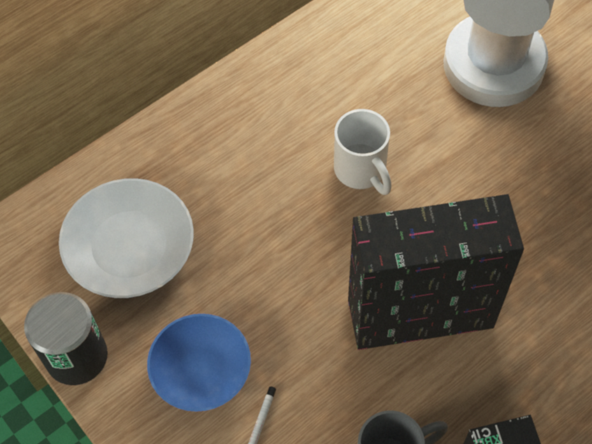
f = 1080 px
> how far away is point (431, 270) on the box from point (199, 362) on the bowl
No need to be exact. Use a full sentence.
The segment joining point (199, 362) on the bowl and point (431, 270) on the box has a length of 32 centimetres.
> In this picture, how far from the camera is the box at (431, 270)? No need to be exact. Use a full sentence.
Measured from the camera, the box at (431, 270) is 112 centimetres away.
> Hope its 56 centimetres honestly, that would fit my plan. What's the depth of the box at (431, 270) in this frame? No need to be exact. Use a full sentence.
The distance from the camera to the box at (431, 270) is 112 centimetres.
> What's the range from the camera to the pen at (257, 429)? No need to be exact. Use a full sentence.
Along the camera's viewing axis, the pen at (257, 429) is 124 centimetres out.
